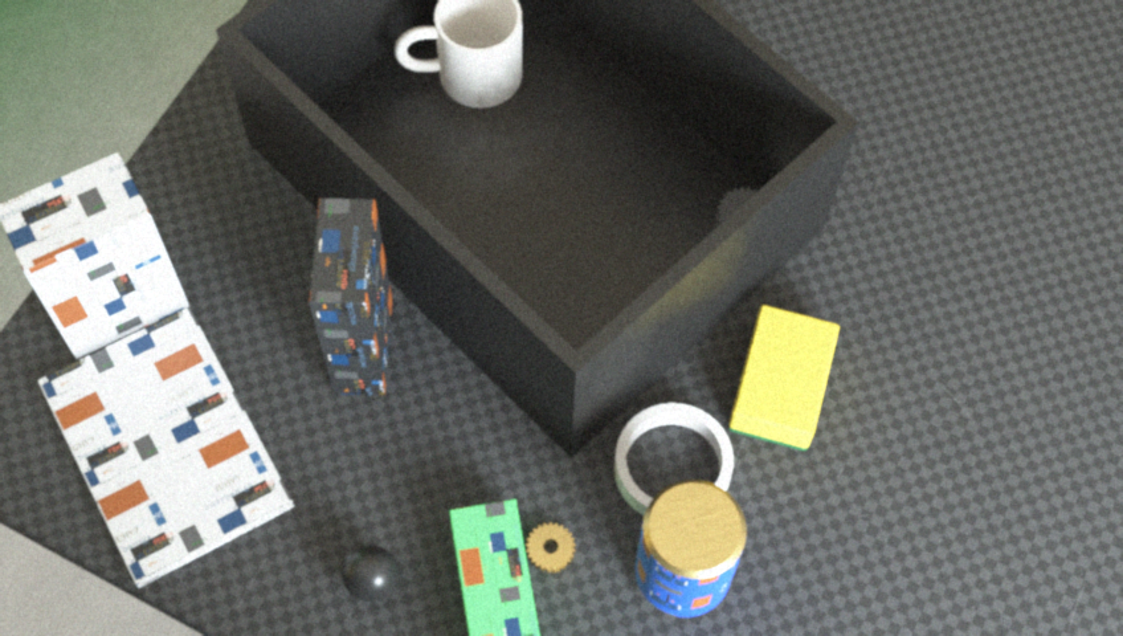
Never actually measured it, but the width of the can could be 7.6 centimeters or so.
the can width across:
7.1 centimeters
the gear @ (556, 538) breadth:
3.6 centimeters
